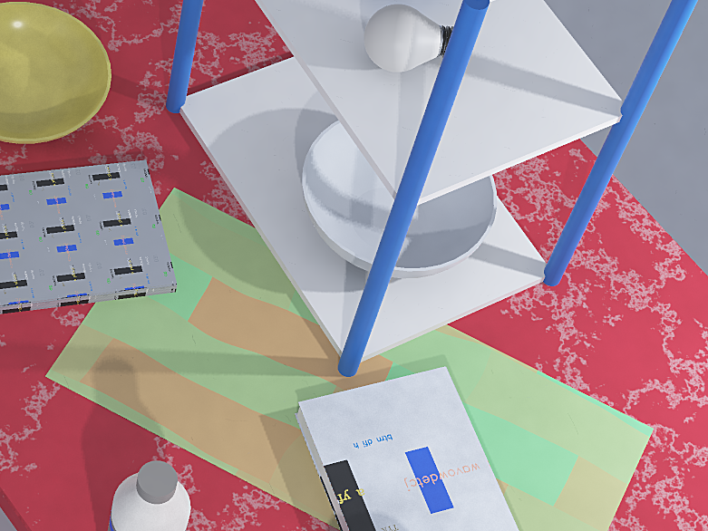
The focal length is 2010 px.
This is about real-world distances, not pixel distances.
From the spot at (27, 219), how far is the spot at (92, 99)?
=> ~0.5 ft
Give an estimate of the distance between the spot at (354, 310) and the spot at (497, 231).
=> ~0.5 ft
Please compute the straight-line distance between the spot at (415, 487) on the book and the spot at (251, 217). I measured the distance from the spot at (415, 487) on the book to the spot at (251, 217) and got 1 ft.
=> 1 ft
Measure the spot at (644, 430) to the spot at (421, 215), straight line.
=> ~0.9 ft
